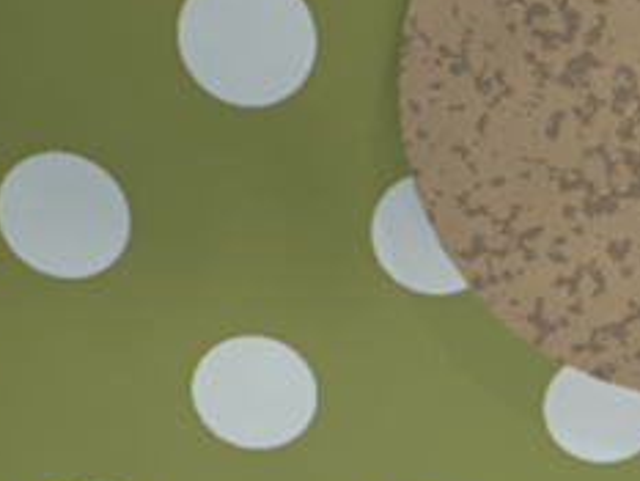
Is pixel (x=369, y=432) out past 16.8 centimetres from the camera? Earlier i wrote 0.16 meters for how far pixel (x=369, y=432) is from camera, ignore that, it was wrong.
yes
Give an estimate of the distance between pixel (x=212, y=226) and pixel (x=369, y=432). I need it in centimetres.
My estimate is 4.3 centimetres.
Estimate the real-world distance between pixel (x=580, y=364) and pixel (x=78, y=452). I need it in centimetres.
approx 8.7 centimetres
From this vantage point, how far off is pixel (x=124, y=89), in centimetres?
Roughly 18.6 centimetres.
